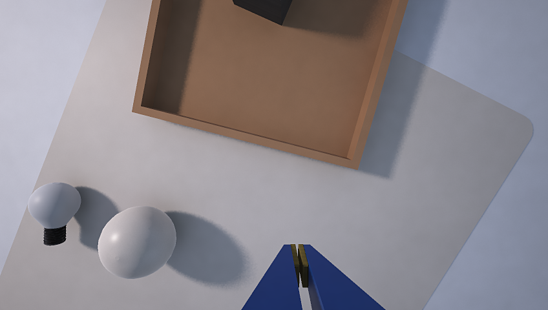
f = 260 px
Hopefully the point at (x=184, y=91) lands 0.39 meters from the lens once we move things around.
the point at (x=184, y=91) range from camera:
0.24 meters
